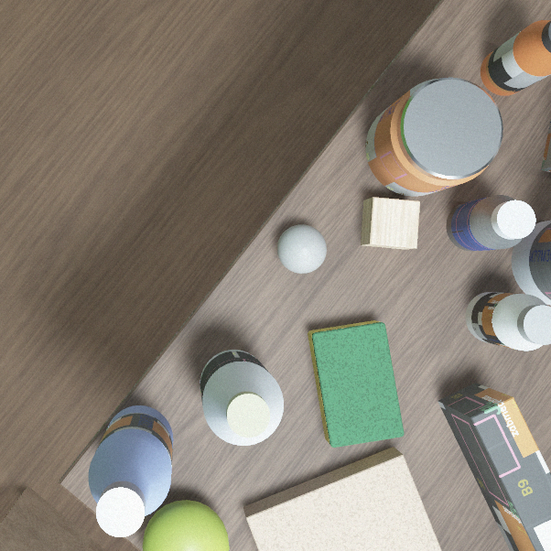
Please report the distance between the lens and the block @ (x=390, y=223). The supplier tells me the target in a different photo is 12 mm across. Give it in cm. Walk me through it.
Real size ≈ 4.6 cm
Edges: (363, 221), (417, 225)
Apparent size = sqrt((417 - 363)^2 + (225 - 221)^2) = 54 px
Focal length ≈ 870 px
Depth = focal length * real size / apparent size = 870 * 4.6 / 54 = 74.1 cm
